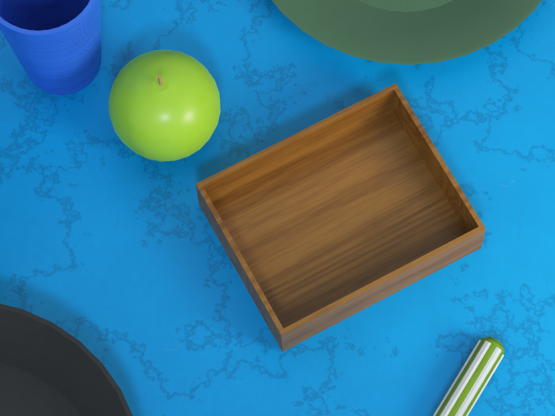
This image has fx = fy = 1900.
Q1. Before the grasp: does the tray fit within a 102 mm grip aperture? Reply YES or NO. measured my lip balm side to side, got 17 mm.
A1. NO

